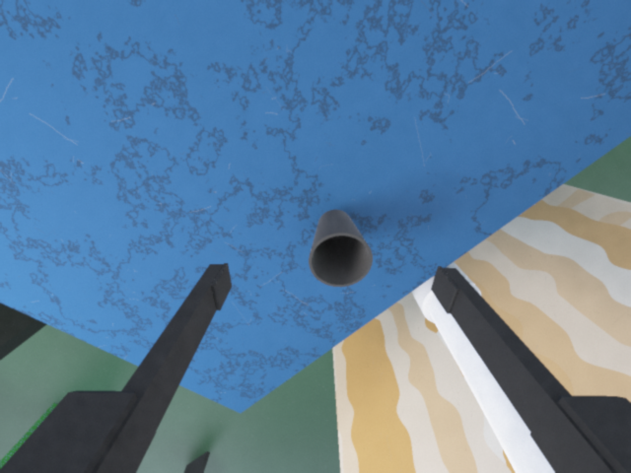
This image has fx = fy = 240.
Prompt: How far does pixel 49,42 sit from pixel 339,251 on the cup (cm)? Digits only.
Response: 38

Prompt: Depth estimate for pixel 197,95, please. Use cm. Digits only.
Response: 26.3

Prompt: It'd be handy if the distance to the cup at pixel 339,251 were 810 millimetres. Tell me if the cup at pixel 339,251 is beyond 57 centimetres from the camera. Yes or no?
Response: no

